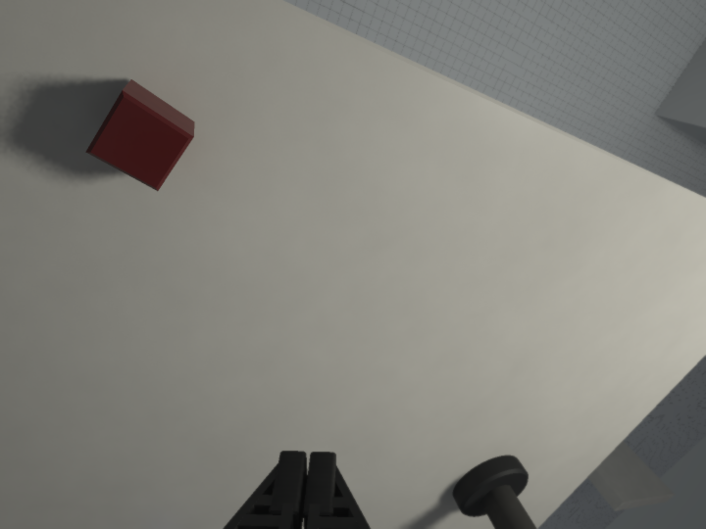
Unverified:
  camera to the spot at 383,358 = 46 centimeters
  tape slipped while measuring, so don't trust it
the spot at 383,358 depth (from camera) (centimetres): 31
